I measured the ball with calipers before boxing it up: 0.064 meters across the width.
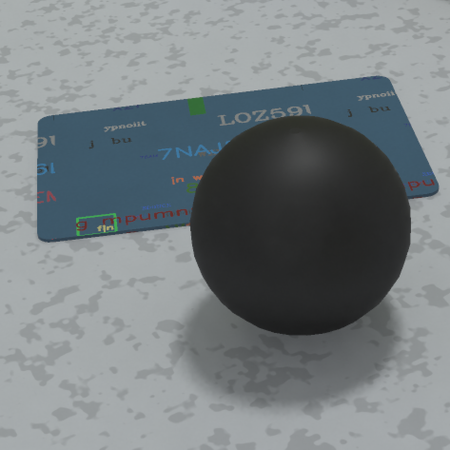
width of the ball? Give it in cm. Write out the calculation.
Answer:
Real span = 6.4 cm (given)
There's nothing to calculate: the width is 6.4 cm.
